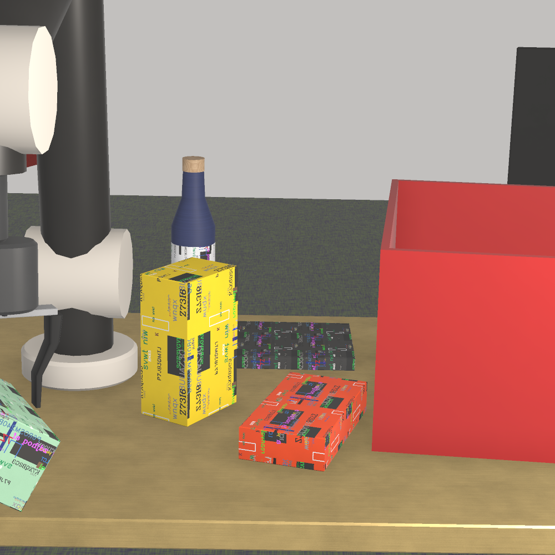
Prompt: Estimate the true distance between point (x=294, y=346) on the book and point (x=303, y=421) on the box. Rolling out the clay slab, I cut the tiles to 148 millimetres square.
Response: Looks like 305 millimetres.

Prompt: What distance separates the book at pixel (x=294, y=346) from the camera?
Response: Estimated at 1608 millimetres.

